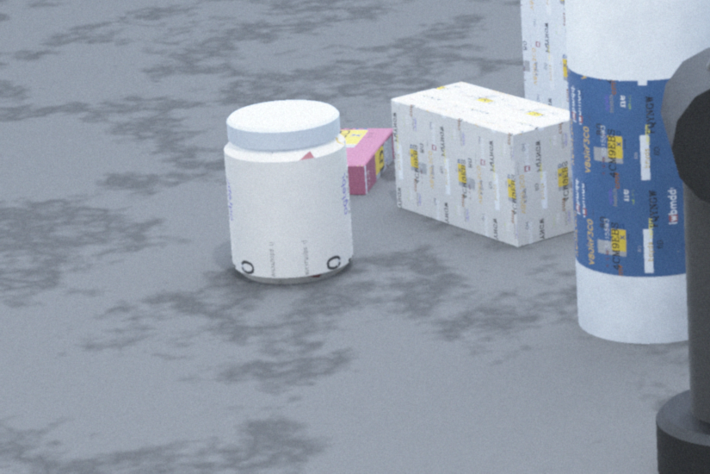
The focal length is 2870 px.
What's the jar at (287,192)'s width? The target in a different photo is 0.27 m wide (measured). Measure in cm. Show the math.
Depth ≈ 177.6 cm
Endpoints: (227, 196), (347, 187)
Size in the image = √((347 − 227)² + (196 − 187)²) = 120 px
Real size = depth × size in the image ÷ focal length = 177.6 × 120 ÷ 2870 = 7.4 cm
